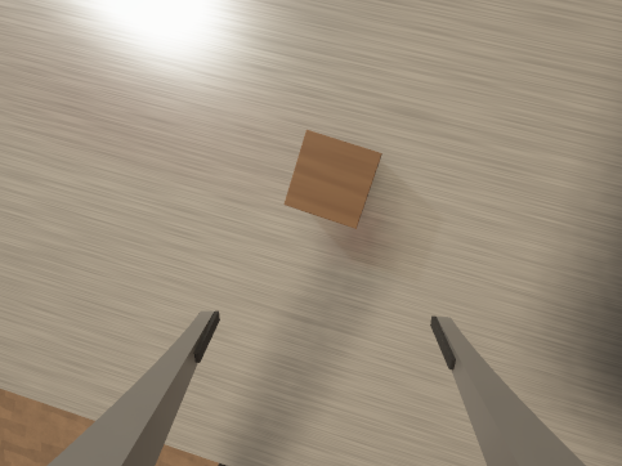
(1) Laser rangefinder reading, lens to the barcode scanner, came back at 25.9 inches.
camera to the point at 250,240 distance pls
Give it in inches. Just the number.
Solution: 11.3
